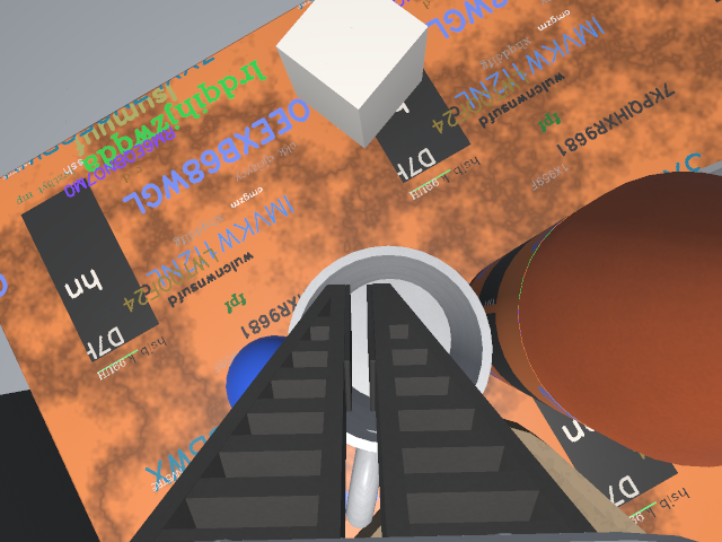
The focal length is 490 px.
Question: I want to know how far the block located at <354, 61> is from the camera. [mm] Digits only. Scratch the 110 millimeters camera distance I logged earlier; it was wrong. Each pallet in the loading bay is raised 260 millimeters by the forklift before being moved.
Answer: 212

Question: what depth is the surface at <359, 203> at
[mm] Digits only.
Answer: 254

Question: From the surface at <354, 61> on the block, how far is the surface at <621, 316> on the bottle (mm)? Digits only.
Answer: 165

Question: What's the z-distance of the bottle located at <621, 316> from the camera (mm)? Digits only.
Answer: 89

